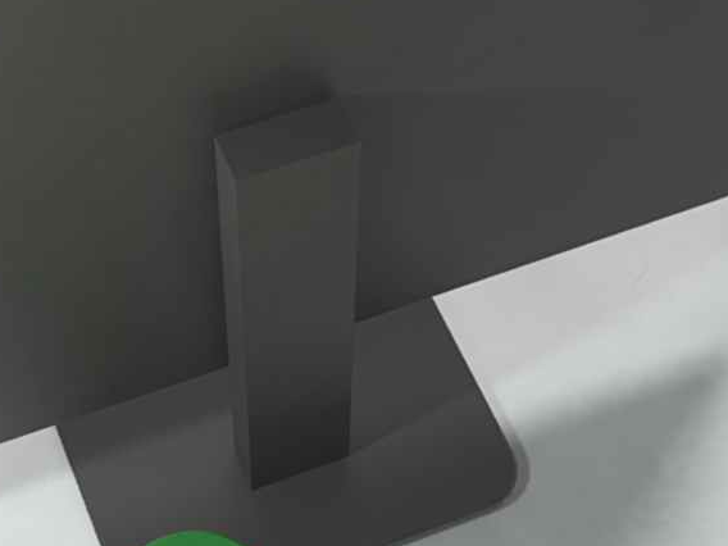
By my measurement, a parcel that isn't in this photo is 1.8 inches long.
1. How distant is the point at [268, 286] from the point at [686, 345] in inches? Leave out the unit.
12.4
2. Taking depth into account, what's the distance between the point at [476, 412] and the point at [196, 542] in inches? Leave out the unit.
8.6
